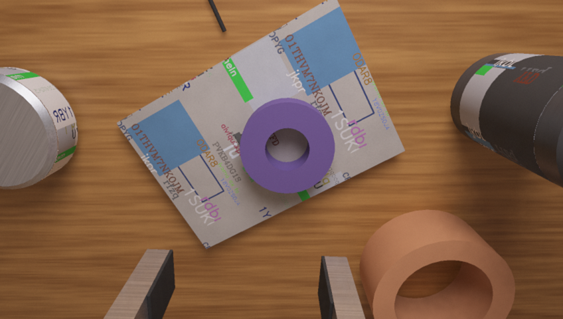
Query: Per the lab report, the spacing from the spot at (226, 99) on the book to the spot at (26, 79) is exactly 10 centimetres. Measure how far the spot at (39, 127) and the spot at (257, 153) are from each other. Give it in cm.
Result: ~11 centimetres
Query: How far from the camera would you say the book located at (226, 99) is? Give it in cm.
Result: ~19 centimetres
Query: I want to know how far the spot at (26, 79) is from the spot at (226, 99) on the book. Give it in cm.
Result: 10 centimetres
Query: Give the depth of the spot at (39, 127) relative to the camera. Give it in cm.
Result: ~18 centimetres
